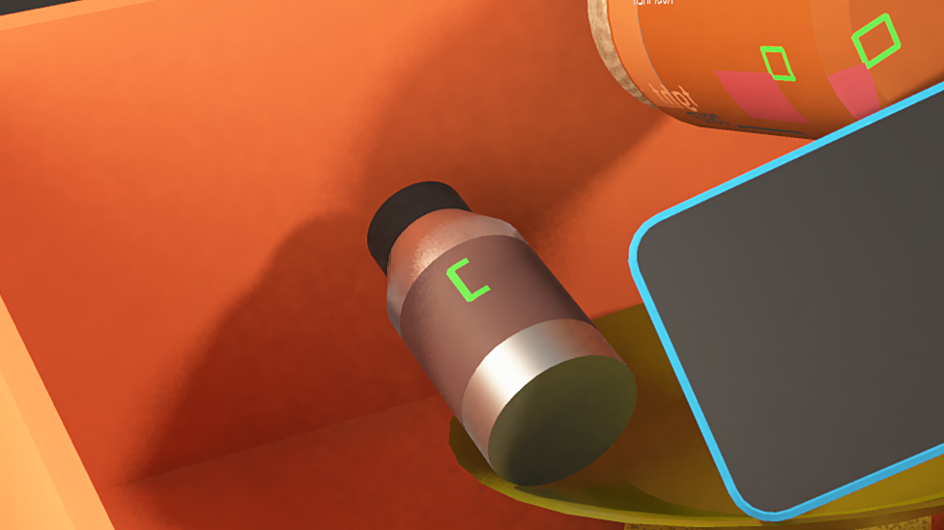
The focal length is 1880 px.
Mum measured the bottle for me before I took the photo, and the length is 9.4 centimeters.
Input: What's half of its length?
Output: Going by the figure you gave, it's 4.7 centimeters.
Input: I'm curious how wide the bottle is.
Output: 4.2 centimeters
